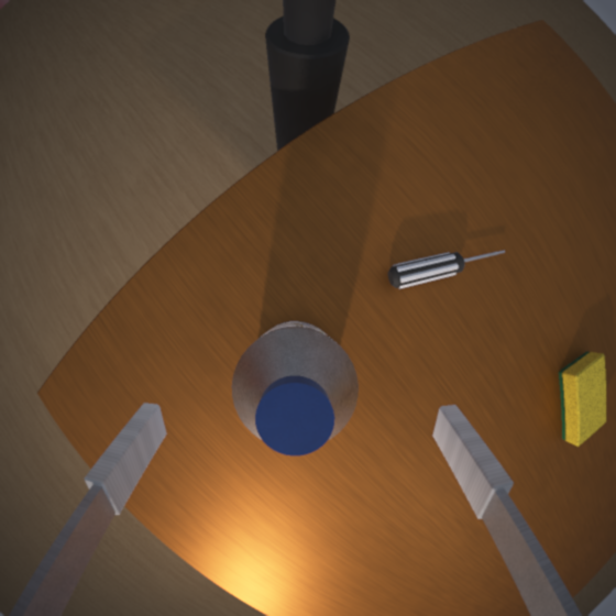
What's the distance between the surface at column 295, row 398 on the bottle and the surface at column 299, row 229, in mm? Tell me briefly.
172 mm or so.
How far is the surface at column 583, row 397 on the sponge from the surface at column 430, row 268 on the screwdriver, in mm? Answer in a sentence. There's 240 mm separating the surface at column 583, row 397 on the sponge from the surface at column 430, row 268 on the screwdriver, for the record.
No need to estimate: it's 240 mm.
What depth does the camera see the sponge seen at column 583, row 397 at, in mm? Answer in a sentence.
It's 233 mm away.
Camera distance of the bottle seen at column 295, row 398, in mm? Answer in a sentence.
It's 111 mm away.
